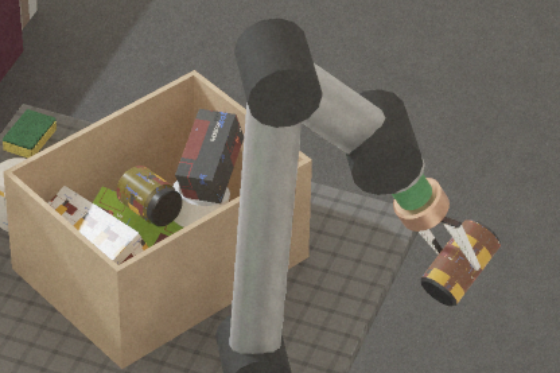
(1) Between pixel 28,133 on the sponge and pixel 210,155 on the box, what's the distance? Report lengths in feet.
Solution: 1.6 ft
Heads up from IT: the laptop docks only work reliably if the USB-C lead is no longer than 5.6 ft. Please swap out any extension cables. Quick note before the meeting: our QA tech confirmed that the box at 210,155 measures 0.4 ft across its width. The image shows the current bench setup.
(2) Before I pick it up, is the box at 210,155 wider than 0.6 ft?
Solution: no
